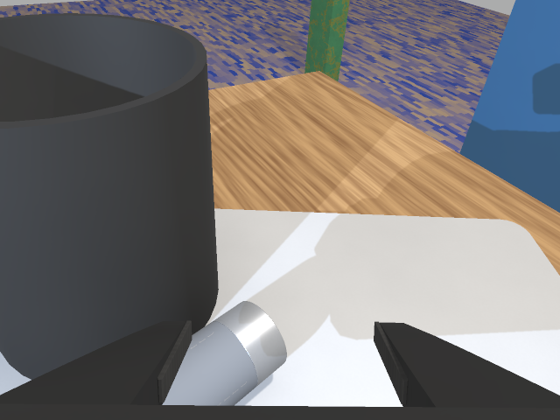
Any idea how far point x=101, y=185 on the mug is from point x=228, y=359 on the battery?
About 2.6 in

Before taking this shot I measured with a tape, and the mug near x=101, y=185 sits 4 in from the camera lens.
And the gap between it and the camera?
4 in

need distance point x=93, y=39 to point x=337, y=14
About 98.2 in

